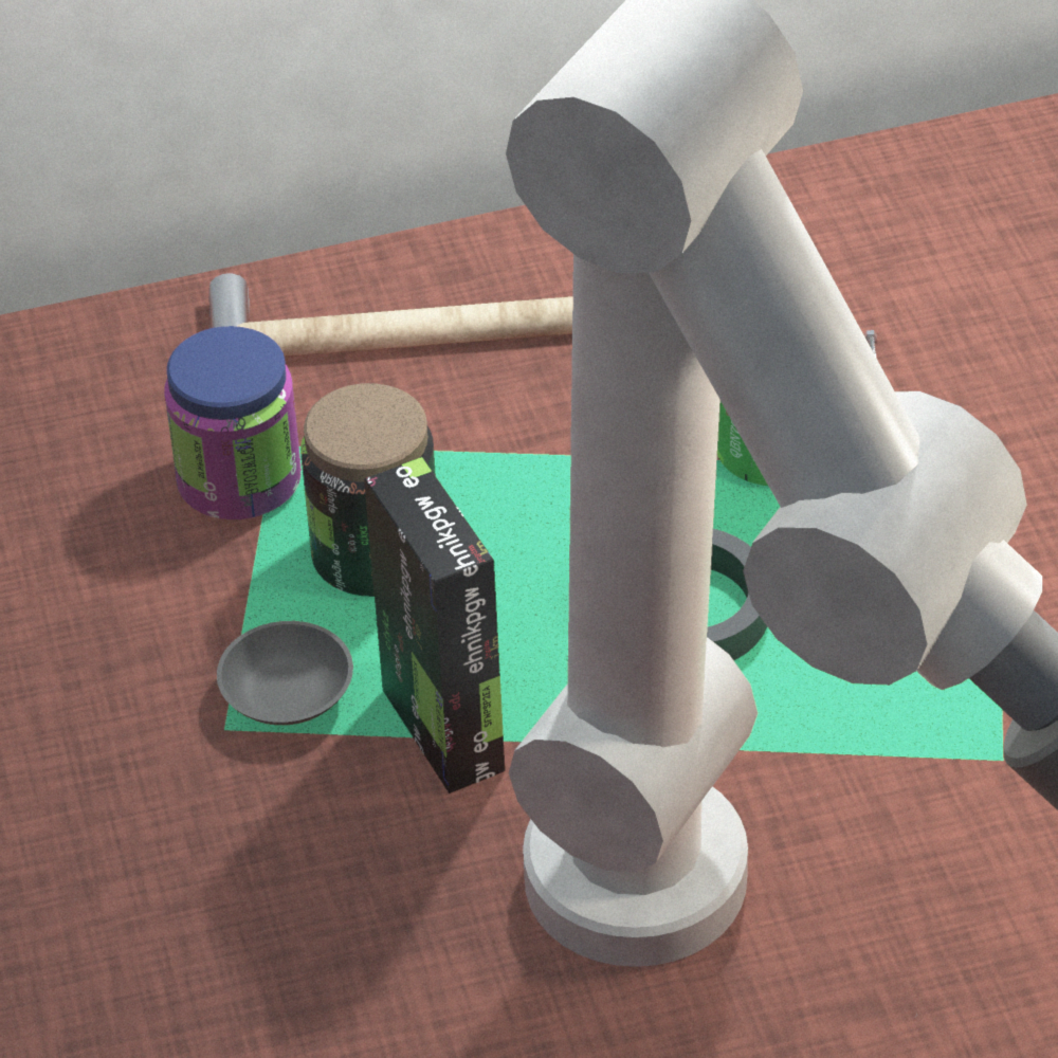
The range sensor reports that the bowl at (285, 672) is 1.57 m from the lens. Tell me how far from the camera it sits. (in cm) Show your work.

Depth = 157.0 cm (from the question)
No estimate is needed, so the answer is 157.0 cm.
